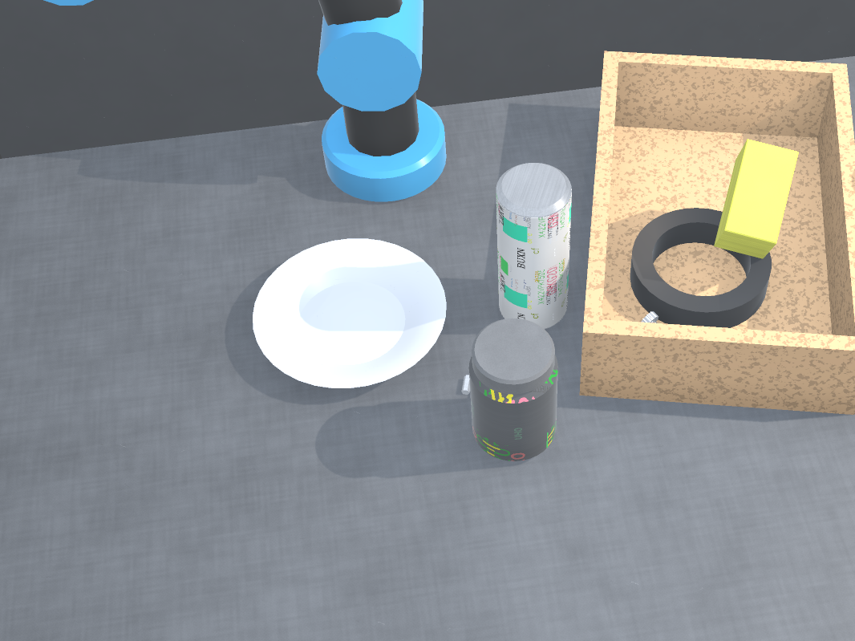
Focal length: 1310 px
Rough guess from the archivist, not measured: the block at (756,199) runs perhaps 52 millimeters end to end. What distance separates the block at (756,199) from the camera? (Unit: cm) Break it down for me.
Actual span ≈ 8.4 cm
Edges: (743, 253), (770, 144)
Span in pixels = √((770 - 743)² + (253 - 144)²) = 112 px
Depth = focal length × actual span / span in pixels = 1310 × 8.4 / 112 = 98.2 cm
